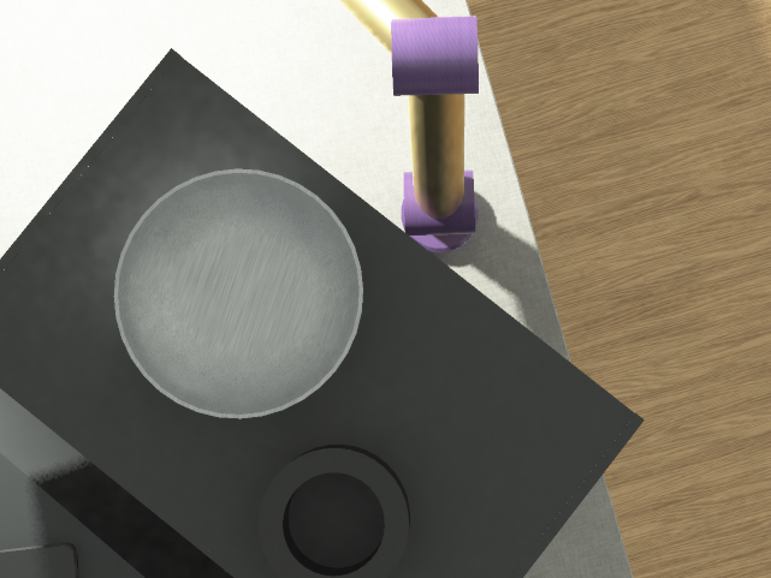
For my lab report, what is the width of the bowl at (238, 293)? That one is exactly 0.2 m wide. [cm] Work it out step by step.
Actual span = 20.0 cm (given)
There's nothing to calculate: the width is 20.0 cm.
